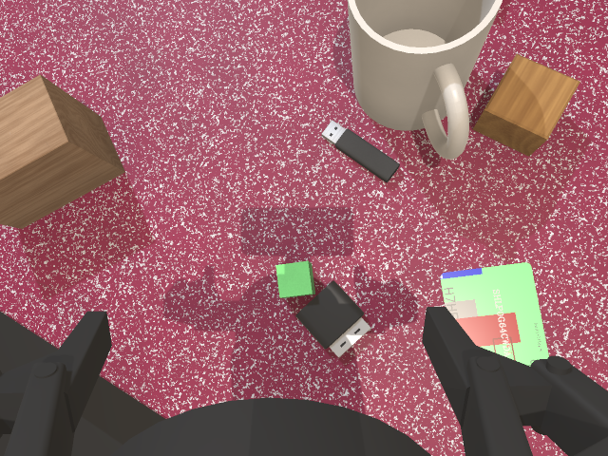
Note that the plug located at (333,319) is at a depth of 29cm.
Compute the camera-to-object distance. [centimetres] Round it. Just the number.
29
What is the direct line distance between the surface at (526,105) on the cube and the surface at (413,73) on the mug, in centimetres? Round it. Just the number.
7
